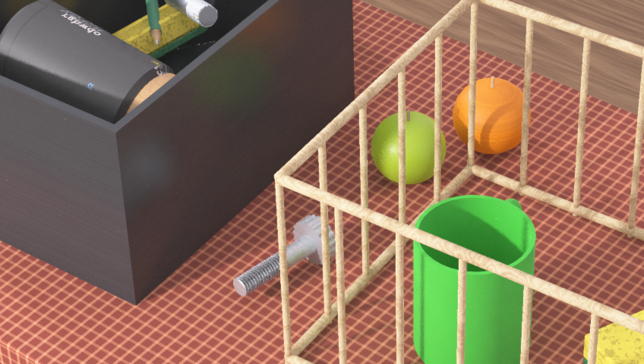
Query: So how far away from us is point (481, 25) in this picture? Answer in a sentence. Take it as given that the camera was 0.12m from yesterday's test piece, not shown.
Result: The distance from the camera to point (481, 25) is 3.3m.
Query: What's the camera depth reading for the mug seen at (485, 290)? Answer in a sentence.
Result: The mug seen at (485, 290) has a depth from the camera of 1.43m.
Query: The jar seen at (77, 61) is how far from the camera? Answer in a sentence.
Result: The camera is separated from the jar seen at (77, 61) by 1.54m.
